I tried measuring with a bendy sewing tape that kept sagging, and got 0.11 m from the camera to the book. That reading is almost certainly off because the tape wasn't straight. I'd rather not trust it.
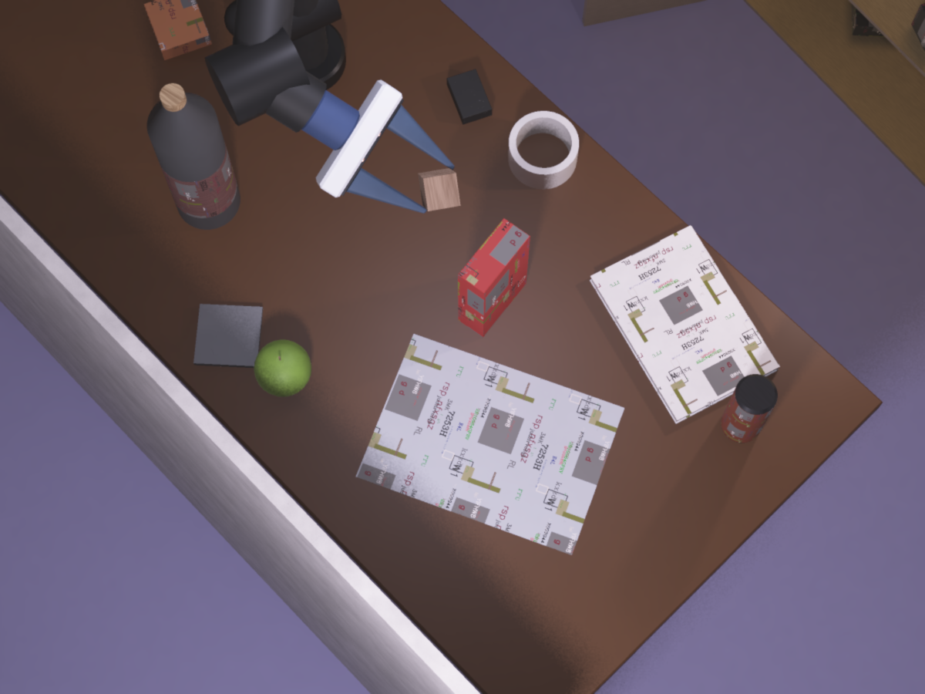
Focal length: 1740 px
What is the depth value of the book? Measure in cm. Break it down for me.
Real size ≈ 23.0 cm
Edge pixels: (641, 251), (728, 395)
Apparent size = √((728 − 641)² + (395 − 251)²) = 168 px
Depth = focal length × real size / apparent size = 1740 × 23.0 / 168 = 238.2 cm
